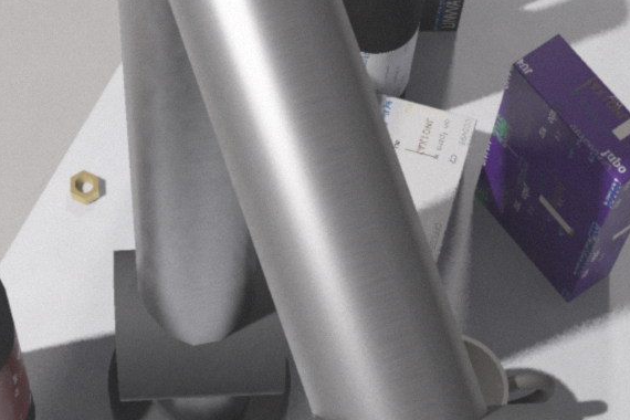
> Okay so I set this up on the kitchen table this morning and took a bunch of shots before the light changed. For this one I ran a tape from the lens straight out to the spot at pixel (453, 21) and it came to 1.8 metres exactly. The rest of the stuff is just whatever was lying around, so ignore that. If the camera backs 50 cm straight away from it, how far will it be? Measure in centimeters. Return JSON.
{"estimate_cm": 230}
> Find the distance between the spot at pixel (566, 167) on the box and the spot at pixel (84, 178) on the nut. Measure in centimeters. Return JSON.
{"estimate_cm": 43.8}
